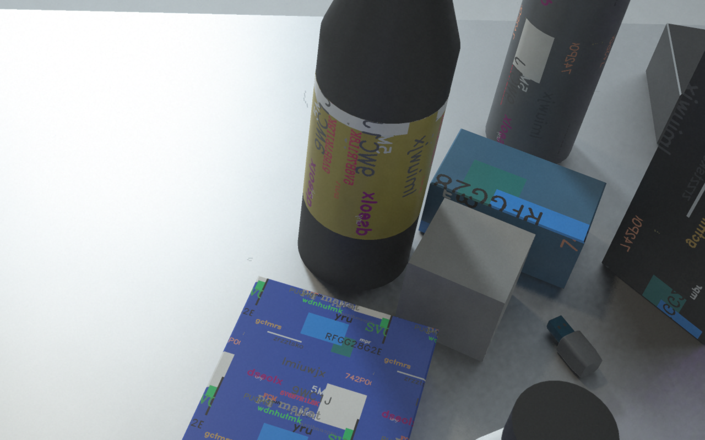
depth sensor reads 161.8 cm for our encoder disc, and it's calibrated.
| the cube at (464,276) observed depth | 43.1 cm |
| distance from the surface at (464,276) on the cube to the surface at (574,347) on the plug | 7.1 cm |
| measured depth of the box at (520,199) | 48.2 cm |
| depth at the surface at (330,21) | 38.5 cm |
